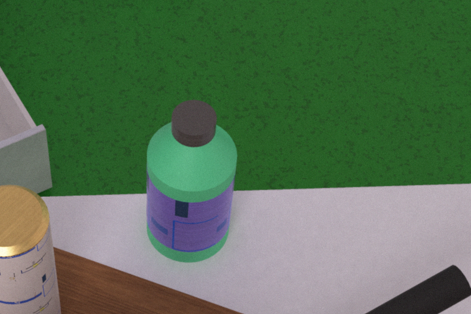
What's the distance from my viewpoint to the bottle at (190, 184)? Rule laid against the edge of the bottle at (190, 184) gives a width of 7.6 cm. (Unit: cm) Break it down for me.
Real size = 7.6 cm (your figure)
Edges: (146, 180), (234, 182)
Apparent size = sqrt((234 - 146)^2 + (182 - 180)^2) = 88 px
Focal length: about 1150 px
Distance = focal length * real size / apparent size = 1150 * 7.6 / 88 = 99.3 cm
